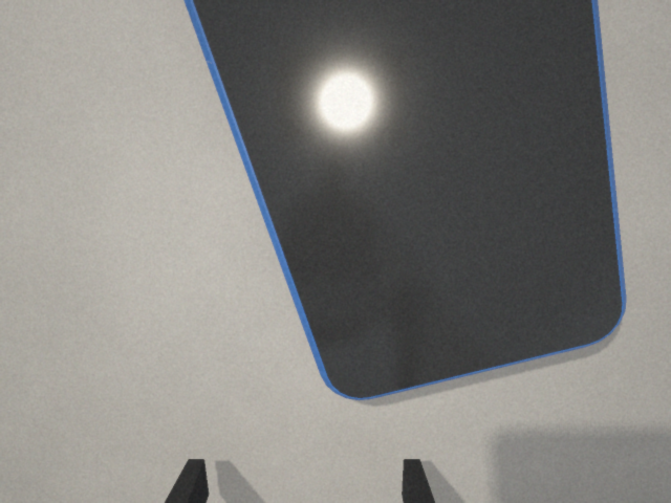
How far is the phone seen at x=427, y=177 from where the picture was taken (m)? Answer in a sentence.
The camera sees the phone seen at x=427, y=177 at a depth of 0.089 m.
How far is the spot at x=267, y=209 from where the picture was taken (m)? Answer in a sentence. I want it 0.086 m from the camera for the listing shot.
The spot at x=267, y=209 sits 0.091 m from the camera.
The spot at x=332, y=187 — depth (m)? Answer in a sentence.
The spot at x=332, y=187 sits 0.089 m from the camera.
